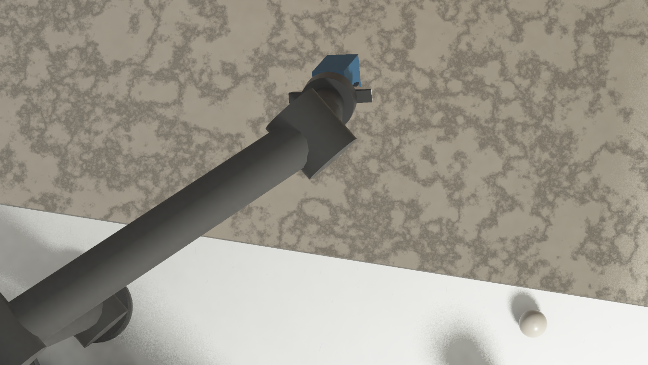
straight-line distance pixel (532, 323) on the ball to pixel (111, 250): 0.7 m
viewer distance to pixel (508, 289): 3 m
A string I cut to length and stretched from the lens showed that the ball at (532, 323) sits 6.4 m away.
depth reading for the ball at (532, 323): 6.4 m
